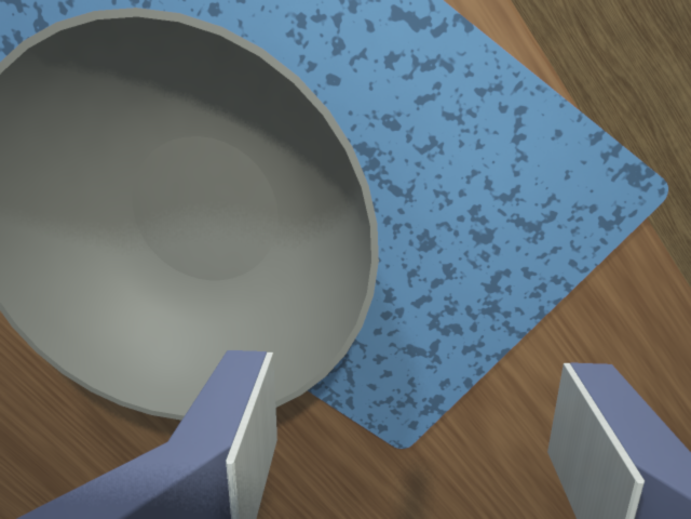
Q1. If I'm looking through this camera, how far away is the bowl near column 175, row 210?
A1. Seen from the camera, the bowl near column 175, row 210 lies at a depth of 27.4 cm.

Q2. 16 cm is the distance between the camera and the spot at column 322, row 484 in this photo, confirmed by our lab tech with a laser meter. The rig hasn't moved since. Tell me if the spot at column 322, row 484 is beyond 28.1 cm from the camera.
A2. Nope

